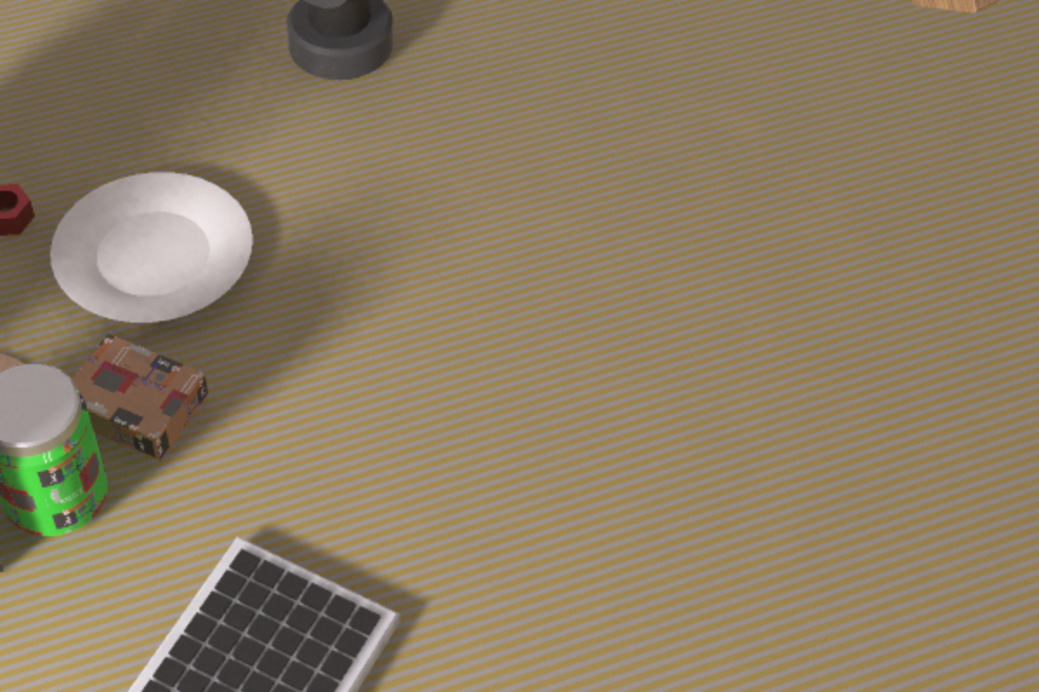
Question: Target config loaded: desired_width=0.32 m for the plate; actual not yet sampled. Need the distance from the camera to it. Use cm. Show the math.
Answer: True size ≈ 16.1 cm
Endpoints: (51, 247), (250, 247)
Size in pixels = 250 - 51 = 199 px
Focal length ≈ 1580 px
Distance from the camera = focal length * true size / size in pixels = 1580 * 16.1 / 199 = 127.8 cm
